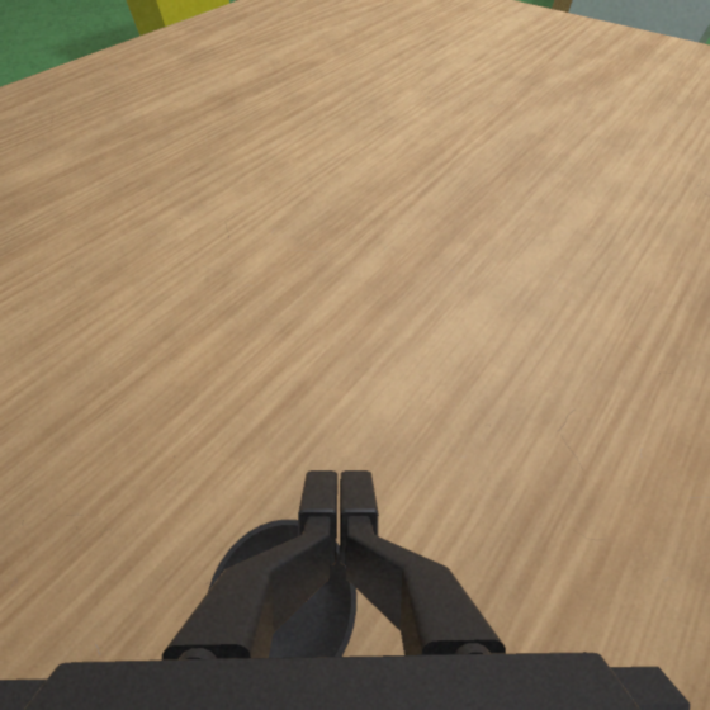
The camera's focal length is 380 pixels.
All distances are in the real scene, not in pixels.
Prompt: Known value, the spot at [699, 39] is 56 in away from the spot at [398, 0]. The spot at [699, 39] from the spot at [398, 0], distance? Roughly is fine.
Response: 56 in

